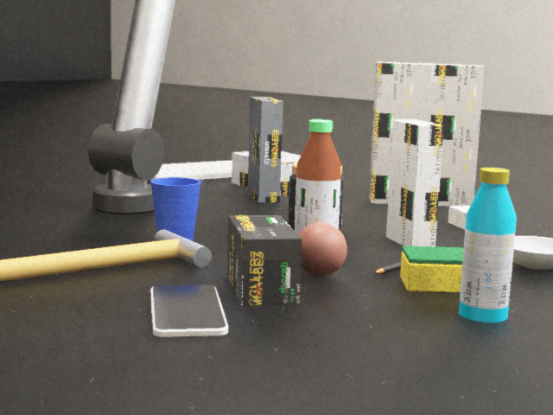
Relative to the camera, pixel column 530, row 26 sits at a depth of 367 centimetres.
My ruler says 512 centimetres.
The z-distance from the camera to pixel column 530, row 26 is 512 centimetres.
